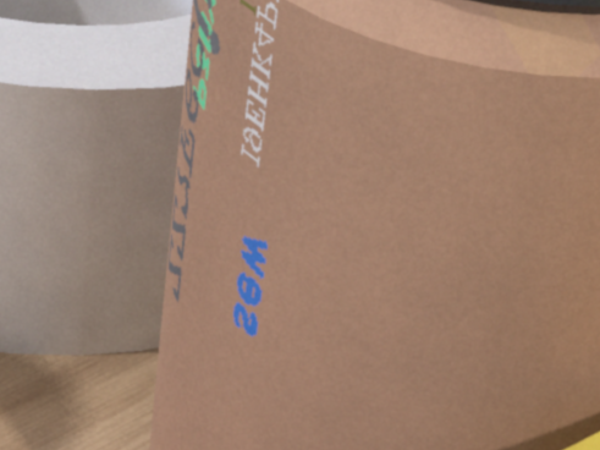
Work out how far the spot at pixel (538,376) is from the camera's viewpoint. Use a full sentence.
In camera coordinates, the spot at pixel (538,376) has a depth of 264 mm.
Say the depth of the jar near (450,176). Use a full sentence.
Along the camera's viewing axis, the jar near (450,176) is 249 mm out.
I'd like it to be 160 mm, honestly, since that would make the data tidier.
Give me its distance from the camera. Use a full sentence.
The distance between the lens and the jar near (450,176) is 249 mm.
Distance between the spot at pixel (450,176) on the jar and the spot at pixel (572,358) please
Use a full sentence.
Taking depth into account, the spot at pixel (450,176) on the jar and the spot at pixel (572,358) are 30 mm apart.
